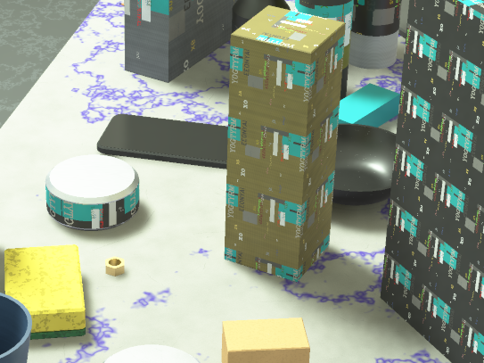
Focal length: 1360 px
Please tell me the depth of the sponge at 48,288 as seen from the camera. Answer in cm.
approx. 109 centimetres
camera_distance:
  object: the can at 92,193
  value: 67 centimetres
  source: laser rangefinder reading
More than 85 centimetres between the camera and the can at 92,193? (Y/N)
N
